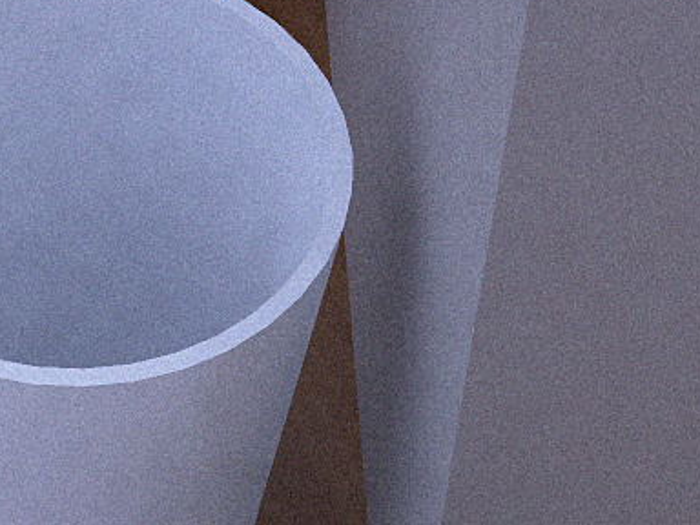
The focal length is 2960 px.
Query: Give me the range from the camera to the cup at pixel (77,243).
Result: 50.3 centimetres
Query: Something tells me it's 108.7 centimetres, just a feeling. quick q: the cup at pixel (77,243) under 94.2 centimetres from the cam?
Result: yep
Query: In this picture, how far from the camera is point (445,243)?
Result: 41.2 centimetres
